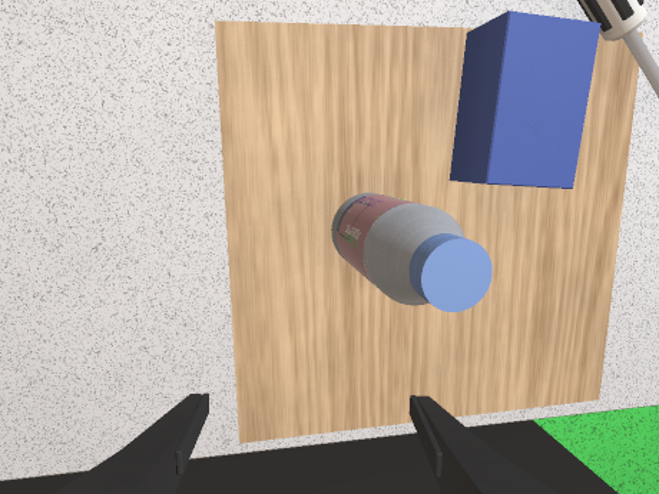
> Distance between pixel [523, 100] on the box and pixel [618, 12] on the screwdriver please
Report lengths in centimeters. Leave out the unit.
9
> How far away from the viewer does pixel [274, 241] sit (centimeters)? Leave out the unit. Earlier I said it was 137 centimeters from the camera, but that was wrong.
29
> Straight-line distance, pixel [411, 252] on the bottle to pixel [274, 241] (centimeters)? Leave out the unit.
12
